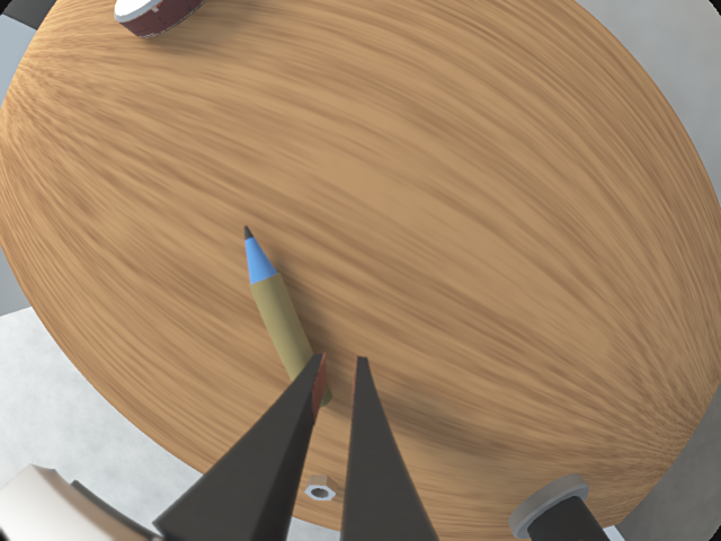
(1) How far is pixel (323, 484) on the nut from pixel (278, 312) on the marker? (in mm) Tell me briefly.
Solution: Straight line: 125 millimetres.
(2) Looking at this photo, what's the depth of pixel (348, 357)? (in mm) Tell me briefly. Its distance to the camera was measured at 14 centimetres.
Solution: Depth: 140 millimetres.
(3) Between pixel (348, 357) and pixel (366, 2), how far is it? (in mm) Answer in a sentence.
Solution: It comes to 211 millimetres.
